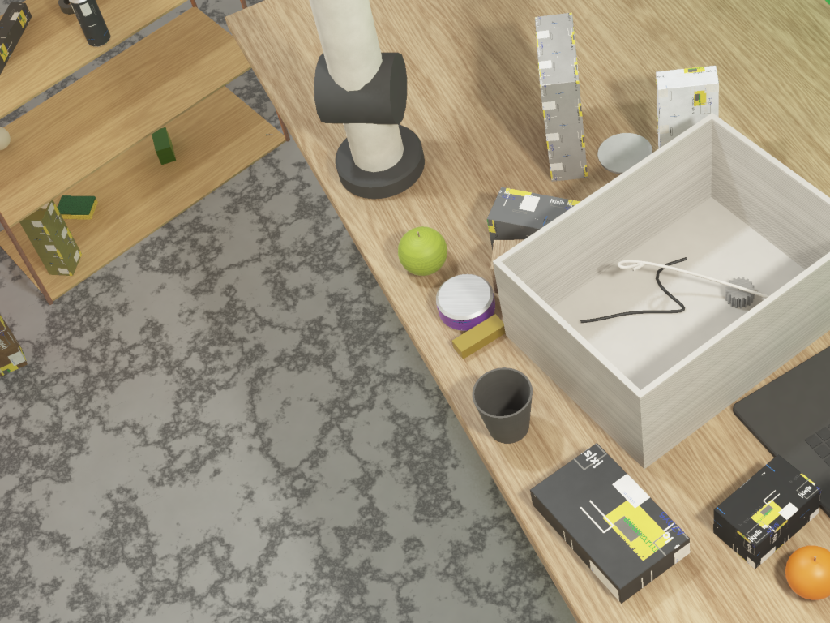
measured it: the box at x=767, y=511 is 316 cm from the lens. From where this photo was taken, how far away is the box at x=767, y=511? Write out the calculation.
Distance from the camera = 316.0 cm (your figure)
There's nothing to calculate: the depth is 316.0 cm.
